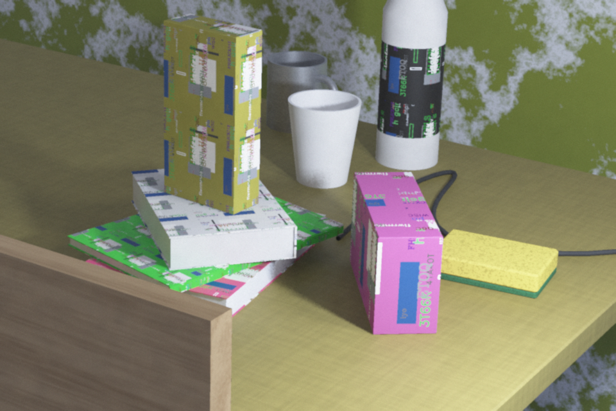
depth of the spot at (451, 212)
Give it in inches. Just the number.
64.7

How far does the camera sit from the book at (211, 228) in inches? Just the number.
55.1

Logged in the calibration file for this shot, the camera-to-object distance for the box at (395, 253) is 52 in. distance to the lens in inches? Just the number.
52

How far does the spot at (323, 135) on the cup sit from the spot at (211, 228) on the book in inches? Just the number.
12

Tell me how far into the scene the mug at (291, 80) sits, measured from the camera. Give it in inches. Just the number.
72.8

